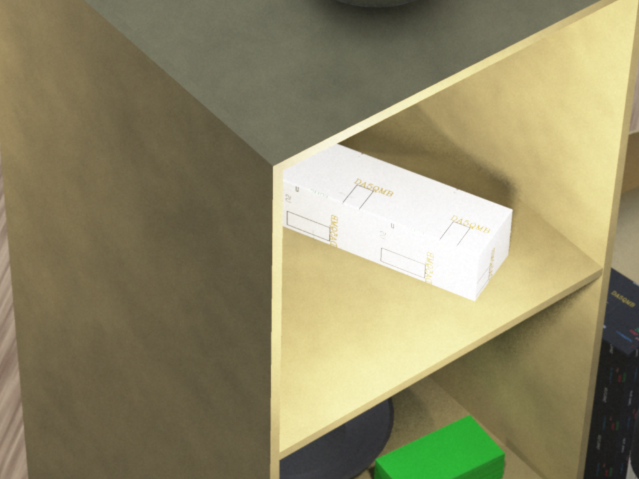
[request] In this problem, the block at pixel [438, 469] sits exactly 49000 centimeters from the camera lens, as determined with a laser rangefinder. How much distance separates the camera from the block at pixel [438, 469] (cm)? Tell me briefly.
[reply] It looks closer to 174 centimeters, so I'd double-check that 49000 centimeters.
